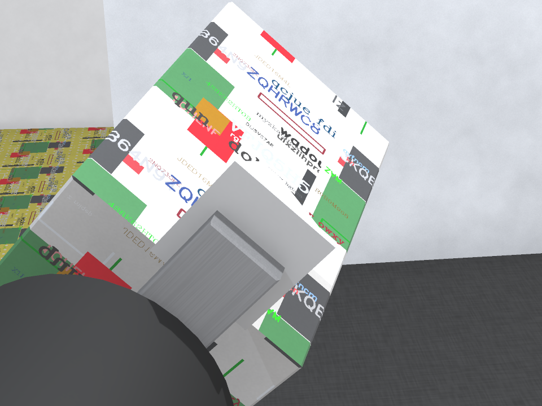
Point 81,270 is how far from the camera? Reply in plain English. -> Approximately 263 millimetres.
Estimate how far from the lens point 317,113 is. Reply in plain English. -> It's roughly 342 millimetres from the lens.
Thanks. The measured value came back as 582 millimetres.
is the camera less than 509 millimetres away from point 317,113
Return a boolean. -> false
